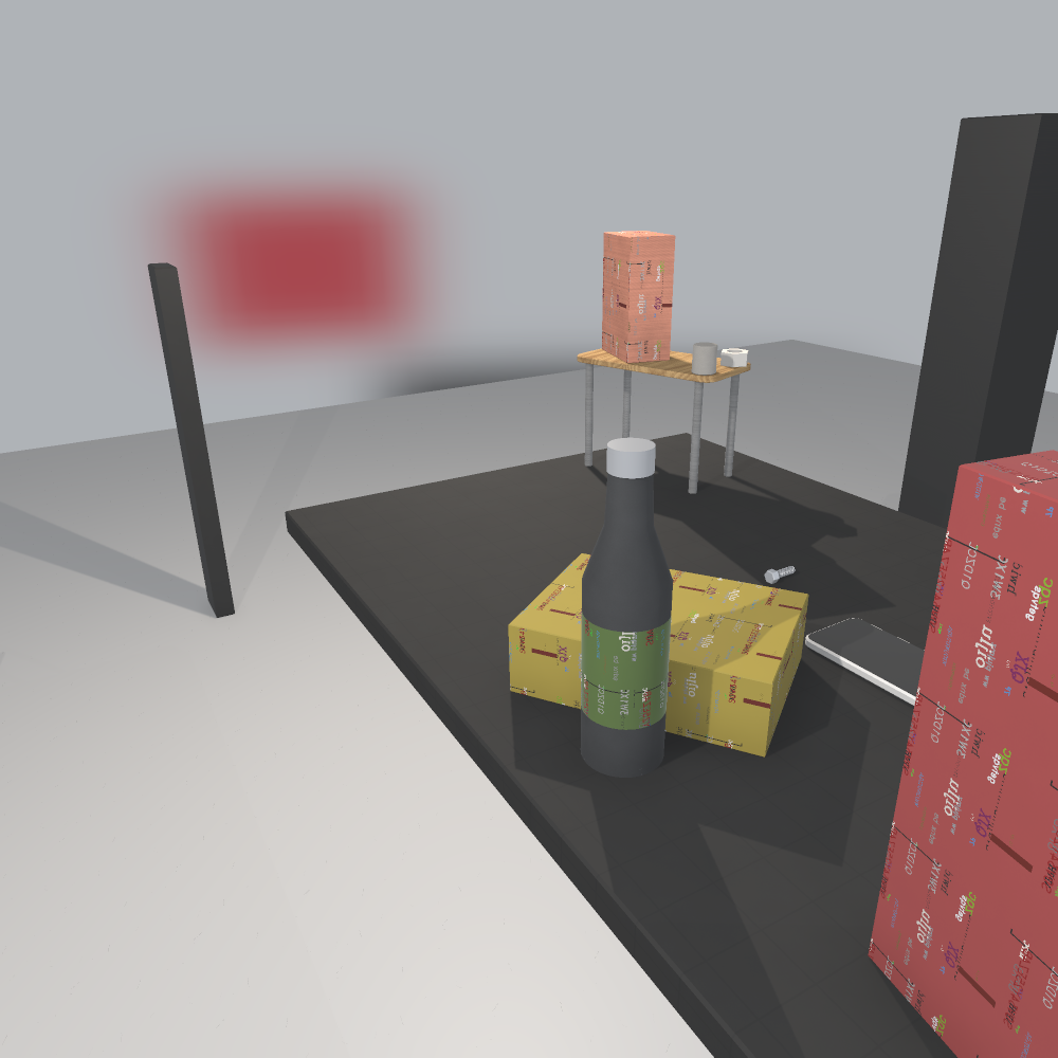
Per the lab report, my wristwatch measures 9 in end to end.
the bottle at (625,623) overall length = 9.3 in
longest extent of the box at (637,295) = 6.3 in
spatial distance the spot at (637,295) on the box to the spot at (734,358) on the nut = 5.7 in
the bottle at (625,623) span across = 2.3 in
